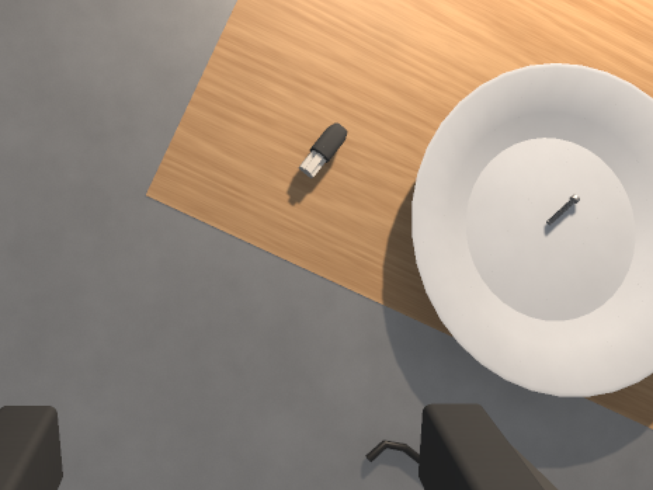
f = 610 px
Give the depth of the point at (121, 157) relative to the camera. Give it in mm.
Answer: 387 mm
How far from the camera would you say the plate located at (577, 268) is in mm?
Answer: 478 mm
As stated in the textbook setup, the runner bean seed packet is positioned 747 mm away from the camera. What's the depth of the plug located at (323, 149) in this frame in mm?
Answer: 414 mm
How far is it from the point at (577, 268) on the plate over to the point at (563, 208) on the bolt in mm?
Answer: 45 mm
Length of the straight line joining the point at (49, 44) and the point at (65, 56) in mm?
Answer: 13 mm
